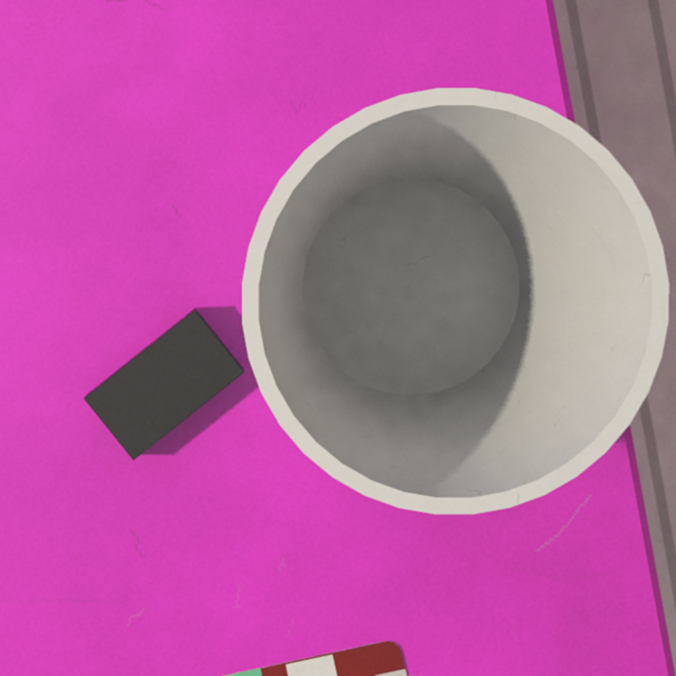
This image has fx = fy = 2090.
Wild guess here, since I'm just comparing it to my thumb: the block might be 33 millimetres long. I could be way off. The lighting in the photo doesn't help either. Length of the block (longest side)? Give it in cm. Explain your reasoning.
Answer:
Depth ≈ 45.5 cm
Opposite edges: (108, 429), (220, 339)
Span in the image = √((220 - 108)² + (429 - 339)²) = 144 px
Real span = depth · span in the image / focal length = 45.5 · 144 / 2090 = 3.1 cm
